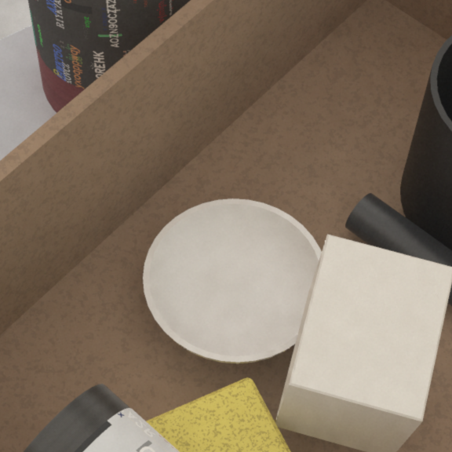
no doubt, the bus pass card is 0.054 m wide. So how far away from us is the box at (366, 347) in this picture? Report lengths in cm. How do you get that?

Real size ~ 5.6 cm
Opposite edges: (299, 331), (433, 365)
Size in pixels = sqrt((433 - 299)**2 + (365 - 331)**2) = 138 px
Focal length ~ 1230 px
Distance = focal length * real size / size in pixels = 1230 * 5.6 / 138 = 49.9 cm
